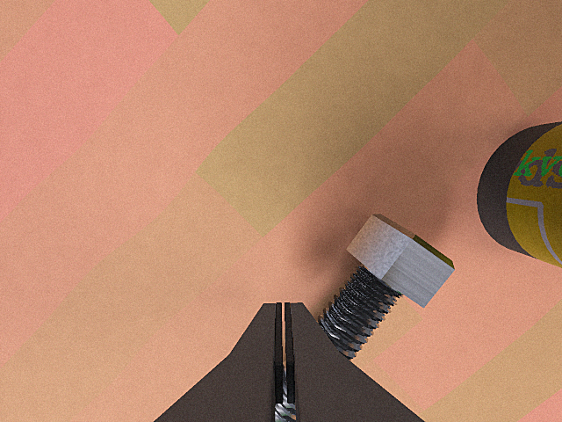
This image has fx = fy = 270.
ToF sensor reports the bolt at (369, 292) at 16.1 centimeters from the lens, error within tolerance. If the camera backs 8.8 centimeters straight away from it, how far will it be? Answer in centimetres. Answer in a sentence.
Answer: That would be 24.9 centimeters.
